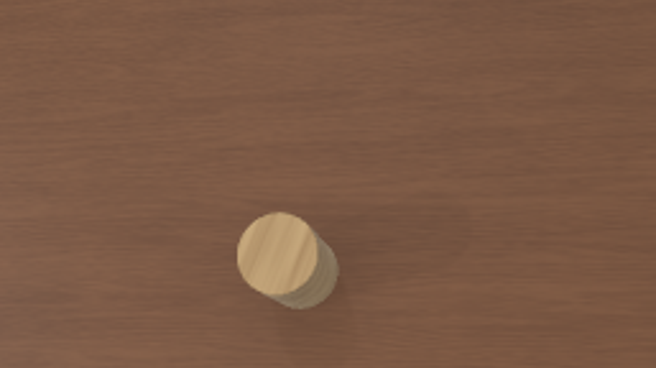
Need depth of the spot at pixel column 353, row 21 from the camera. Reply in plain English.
Measured from the camera, the spot at pixel column 353, row 21 is 0.512 m away.
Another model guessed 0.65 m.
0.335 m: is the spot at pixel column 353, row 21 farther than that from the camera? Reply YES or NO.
YES
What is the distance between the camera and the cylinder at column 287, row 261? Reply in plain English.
The distance from the camera to the cylinder at column 287, row 261 is 0.42 m.
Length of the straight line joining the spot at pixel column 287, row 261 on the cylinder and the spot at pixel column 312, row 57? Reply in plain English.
The distance from the spot at pixel column 287, row 261 on the cylinder to the spot at pixel column 312, row 57 is 0.148 m.
